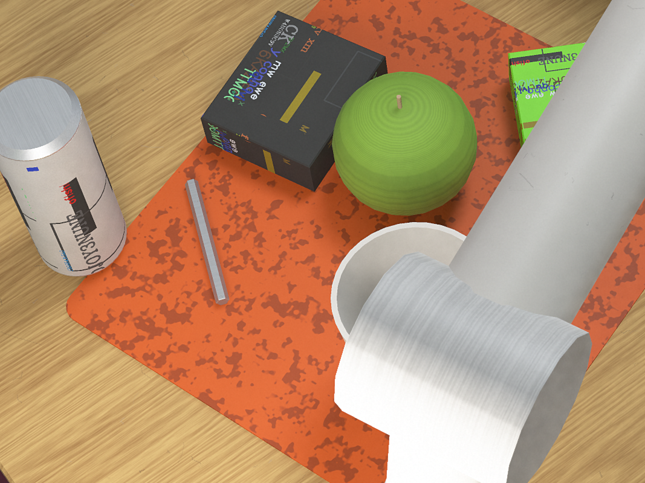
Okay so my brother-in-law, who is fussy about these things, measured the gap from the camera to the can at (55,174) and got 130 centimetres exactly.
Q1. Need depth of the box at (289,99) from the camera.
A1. 144 centimetres

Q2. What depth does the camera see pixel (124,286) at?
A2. 141.6 centimetres

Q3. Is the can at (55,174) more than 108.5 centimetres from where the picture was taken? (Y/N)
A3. Y

